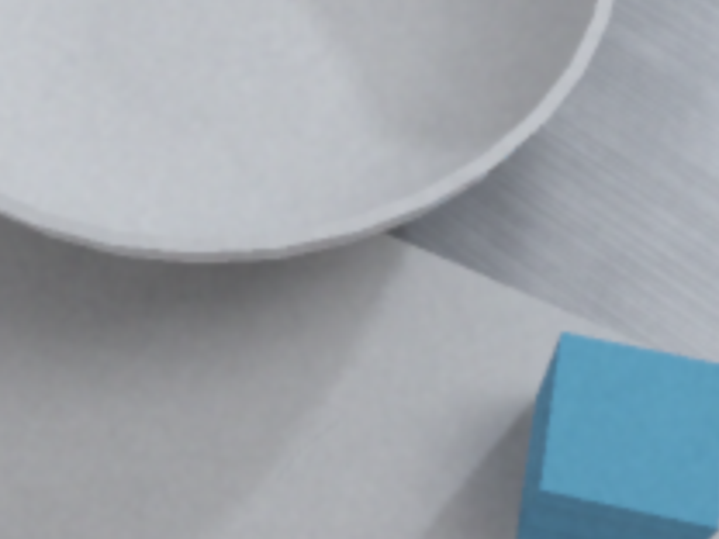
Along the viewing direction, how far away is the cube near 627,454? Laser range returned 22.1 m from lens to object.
It looks closer to 22.1 cm, so I'd double-check that 22.1 m.
